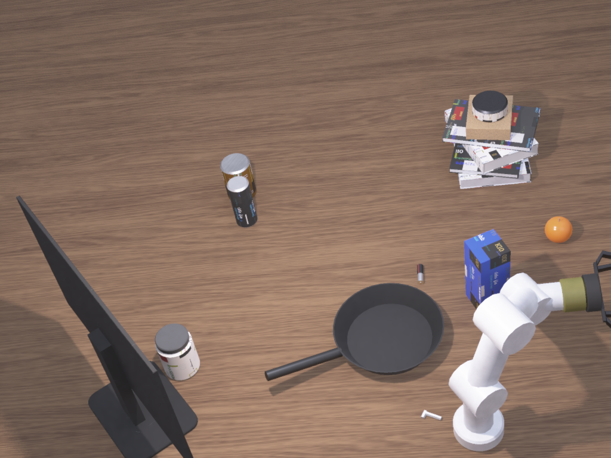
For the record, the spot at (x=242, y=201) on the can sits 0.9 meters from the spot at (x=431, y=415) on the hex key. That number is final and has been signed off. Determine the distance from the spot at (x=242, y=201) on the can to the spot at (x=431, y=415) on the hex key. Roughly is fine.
0.9 meters

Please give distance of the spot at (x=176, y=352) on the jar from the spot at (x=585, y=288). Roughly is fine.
1.1 meters

